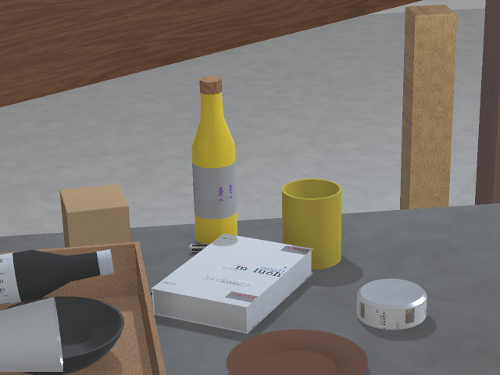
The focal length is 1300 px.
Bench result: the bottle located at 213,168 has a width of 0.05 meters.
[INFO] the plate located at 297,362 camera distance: 1.29 meters
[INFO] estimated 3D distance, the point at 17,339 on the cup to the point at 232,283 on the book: 0.3 meters
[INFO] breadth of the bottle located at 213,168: 0.05 meters
